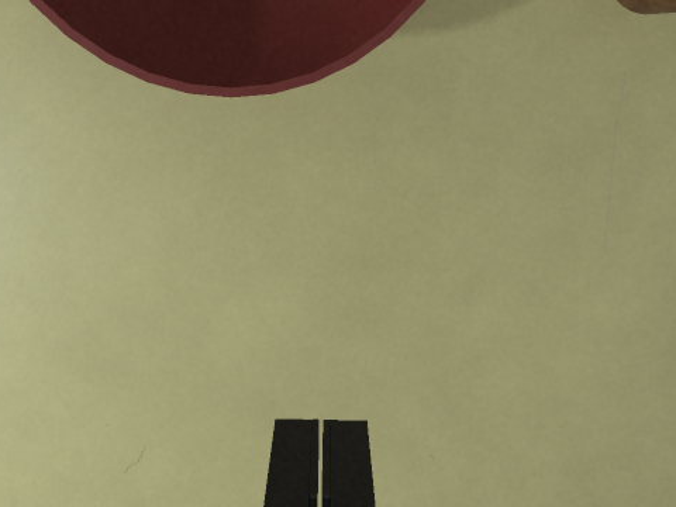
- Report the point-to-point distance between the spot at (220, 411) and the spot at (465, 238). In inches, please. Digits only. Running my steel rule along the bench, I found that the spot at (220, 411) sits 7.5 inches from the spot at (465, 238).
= 7.5
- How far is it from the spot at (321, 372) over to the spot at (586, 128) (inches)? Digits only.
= 8.2
